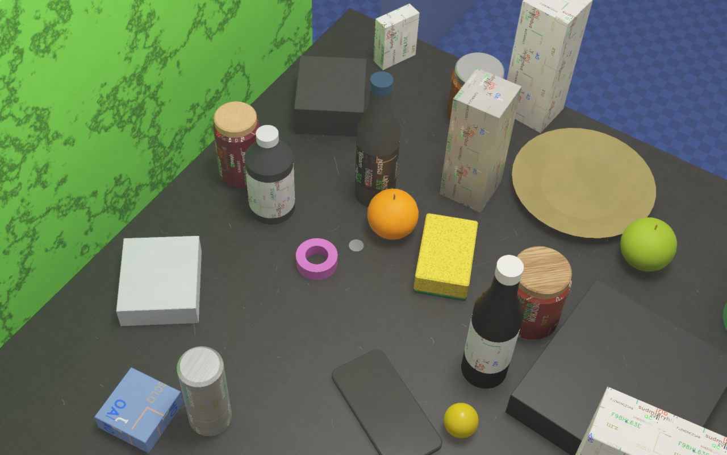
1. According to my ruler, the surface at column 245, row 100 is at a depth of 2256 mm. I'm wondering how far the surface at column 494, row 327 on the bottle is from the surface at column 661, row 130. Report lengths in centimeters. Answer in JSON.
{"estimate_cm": 223.9}
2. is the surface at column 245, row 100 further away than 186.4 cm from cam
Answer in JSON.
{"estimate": true}
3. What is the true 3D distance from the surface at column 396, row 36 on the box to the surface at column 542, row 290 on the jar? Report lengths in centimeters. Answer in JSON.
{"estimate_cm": 71.7}
